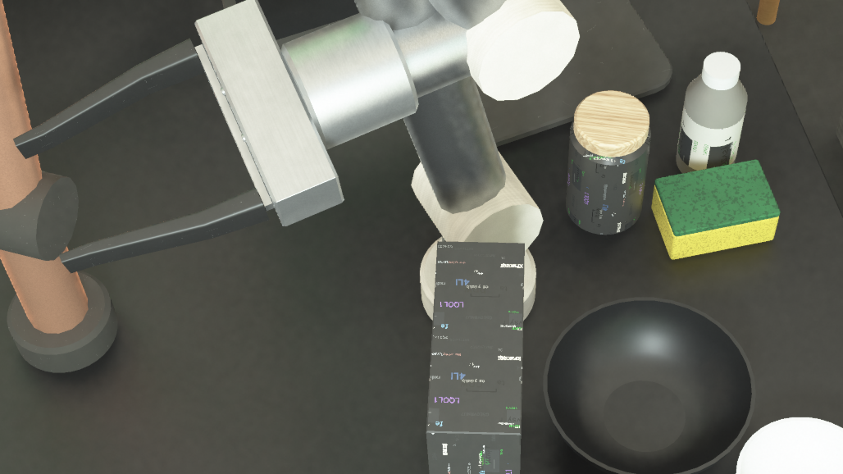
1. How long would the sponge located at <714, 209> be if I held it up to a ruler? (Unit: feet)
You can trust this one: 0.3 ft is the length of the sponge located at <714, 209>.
0.3
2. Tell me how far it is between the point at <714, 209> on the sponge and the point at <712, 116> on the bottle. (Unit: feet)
0.2
